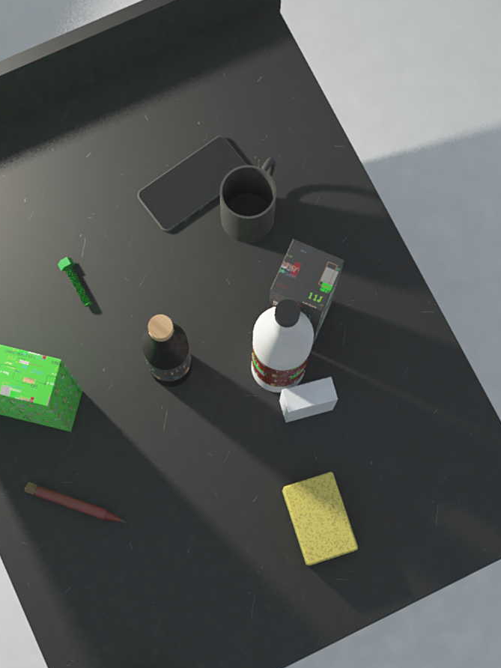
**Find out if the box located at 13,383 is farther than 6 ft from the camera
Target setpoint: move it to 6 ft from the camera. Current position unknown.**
nope

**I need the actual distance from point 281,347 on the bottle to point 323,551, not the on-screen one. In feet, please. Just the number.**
1

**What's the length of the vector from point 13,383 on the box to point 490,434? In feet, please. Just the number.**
2

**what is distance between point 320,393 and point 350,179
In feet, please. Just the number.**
1

